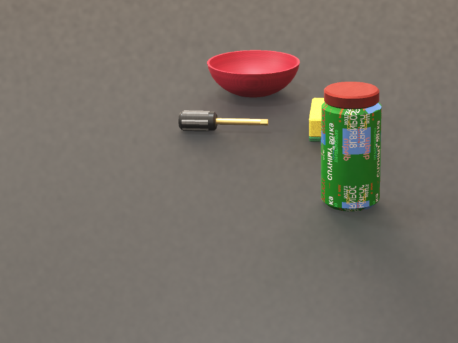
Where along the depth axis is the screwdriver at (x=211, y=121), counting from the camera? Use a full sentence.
The z-distance from the camera to the screwdriver at (x=211, y=121) is 1.59 m.
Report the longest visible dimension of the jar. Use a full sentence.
Along its longest axis, the jar measures 0.15 m.
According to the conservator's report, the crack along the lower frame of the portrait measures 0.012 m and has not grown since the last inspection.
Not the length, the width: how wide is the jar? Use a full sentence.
Width-wise, the jar comes in at 0.07 m.
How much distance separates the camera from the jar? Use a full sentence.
The jar is at a depth of 1.3 m.
